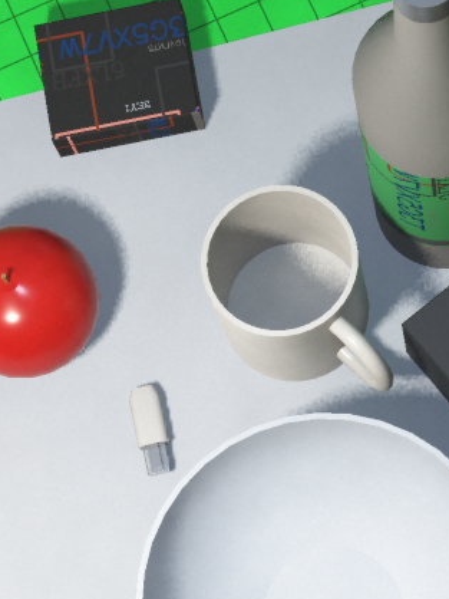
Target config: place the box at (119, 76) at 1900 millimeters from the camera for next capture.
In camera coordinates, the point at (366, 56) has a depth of 1089 millimeters.
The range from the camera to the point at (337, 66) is 1308 millimeters.
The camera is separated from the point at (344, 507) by 1229 millimeters.
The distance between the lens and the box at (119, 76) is 1291 millimeters.
